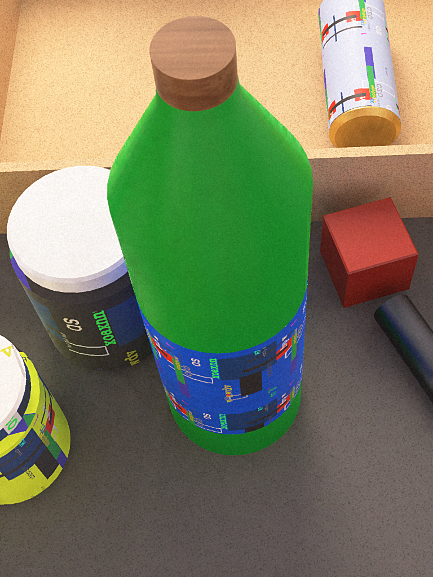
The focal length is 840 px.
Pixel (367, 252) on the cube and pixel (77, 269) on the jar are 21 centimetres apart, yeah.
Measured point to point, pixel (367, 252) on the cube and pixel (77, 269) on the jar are 21 centimetres apart.
